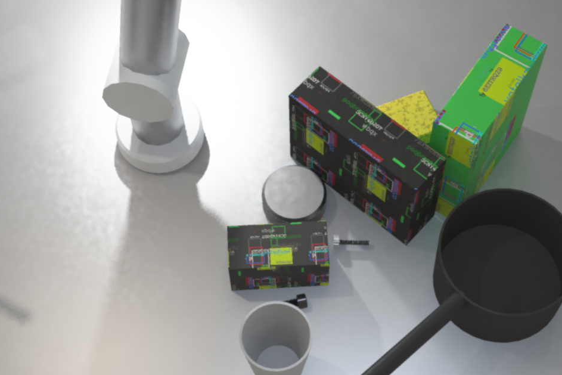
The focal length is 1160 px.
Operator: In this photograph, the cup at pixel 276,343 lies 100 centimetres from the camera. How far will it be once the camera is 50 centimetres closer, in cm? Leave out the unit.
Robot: 50
